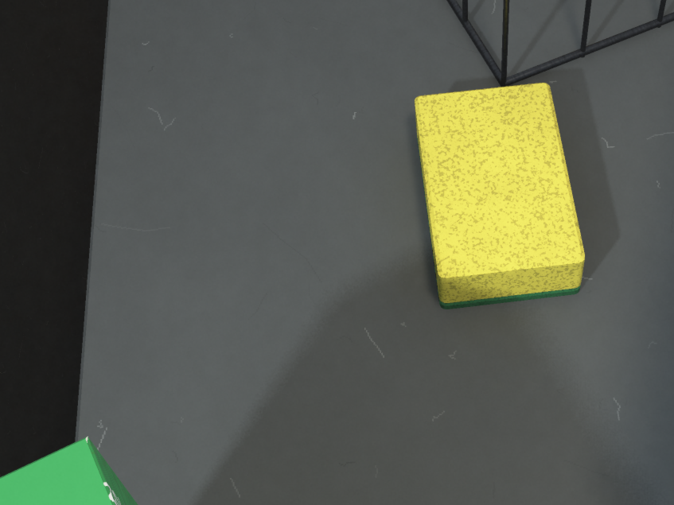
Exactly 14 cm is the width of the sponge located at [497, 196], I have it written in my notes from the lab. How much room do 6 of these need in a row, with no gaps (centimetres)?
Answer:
84
